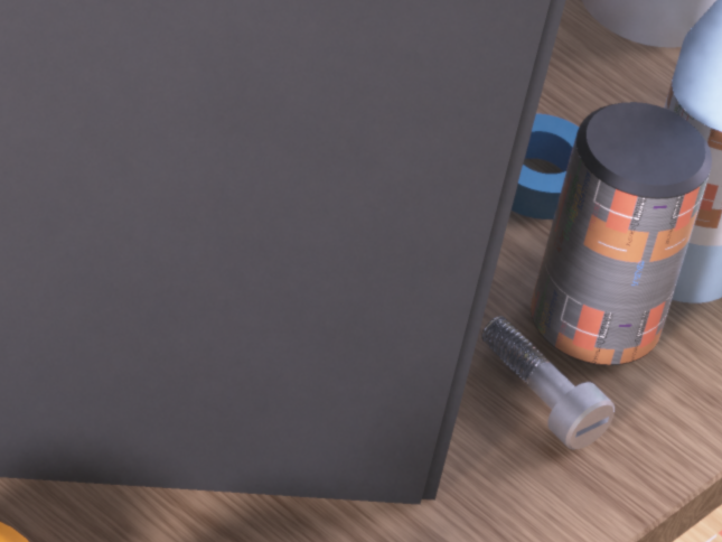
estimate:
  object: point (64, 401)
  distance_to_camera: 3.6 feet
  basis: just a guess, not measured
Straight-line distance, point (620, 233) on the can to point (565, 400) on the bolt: 0.3 feet.
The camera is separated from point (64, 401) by 6.5 feet.
